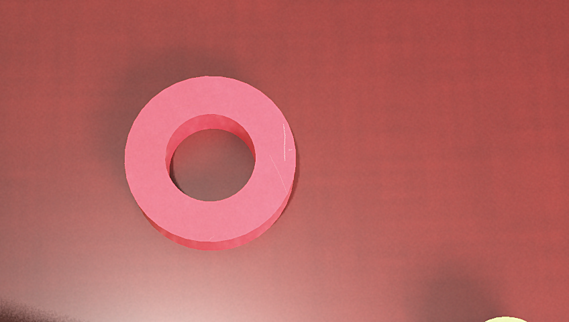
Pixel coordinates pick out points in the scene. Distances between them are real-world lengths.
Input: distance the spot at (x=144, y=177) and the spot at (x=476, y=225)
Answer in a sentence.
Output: Between the spot at (x=144, y=177) and the spot at (x=476, y=225), the distance is 0.12 m.
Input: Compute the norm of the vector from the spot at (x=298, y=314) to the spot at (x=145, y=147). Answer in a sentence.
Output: From the spot at (x=298, y=314) to the spot at (x=145, y=147) it is 0.08 m.
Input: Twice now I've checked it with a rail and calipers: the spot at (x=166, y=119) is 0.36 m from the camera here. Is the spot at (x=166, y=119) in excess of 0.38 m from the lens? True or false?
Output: False.
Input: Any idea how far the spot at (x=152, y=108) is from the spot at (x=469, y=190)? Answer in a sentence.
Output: The Euclidean distance from the spot at (x=152, y=108) to the spot at (x=469, y=190) measures 0.11 m.
